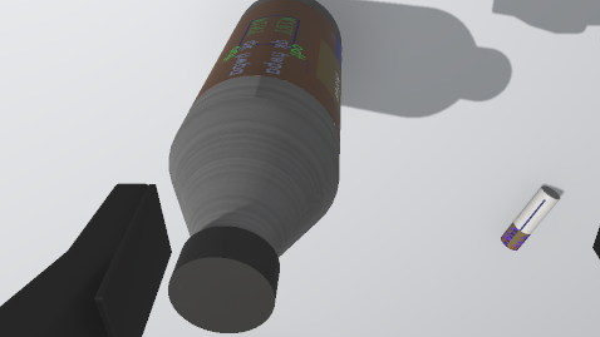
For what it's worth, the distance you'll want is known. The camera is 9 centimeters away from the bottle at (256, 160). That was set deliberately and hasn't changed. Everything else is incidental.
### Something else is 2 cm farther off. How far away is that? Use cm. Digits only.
11

